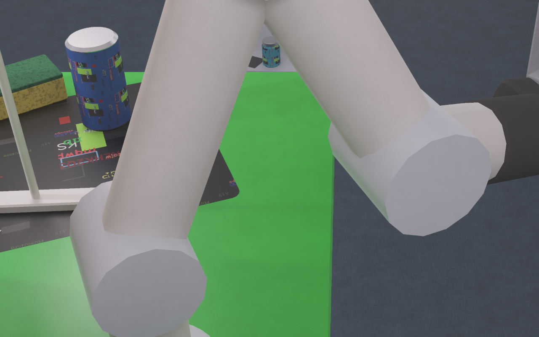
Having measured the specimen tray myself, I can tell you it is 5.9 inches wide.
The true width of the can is 2.5 inches.
